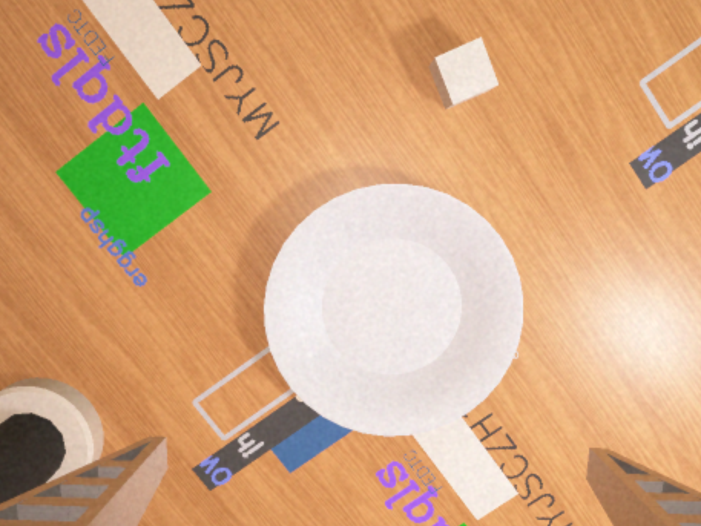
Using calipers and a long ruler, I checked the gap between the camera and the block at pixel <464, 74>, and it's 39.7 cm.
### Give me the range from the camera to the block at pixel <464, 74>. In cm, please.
The stated value is 39.7 centimeters.

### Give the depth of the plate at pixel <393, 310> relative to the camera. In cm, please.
The depth is 45.5 centimeters.

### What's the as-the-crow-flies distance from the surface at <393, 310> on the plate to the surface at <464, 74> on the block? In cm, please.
It comes to 18.5 centimeters.

